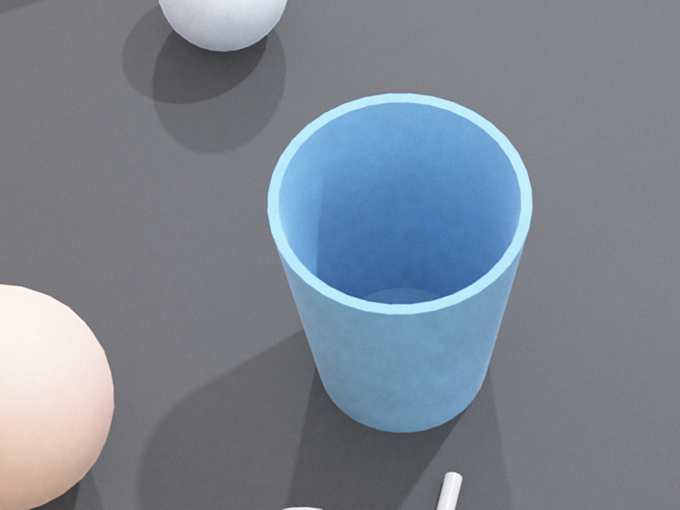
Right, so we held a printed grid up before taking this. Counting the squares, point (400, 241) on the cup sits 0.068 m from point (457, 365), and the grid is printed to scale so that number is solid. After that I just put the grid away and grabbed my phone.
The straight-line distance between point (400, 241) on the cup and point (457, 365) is 0.068 m.
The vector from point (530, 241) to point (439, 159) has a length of 0.087 m.
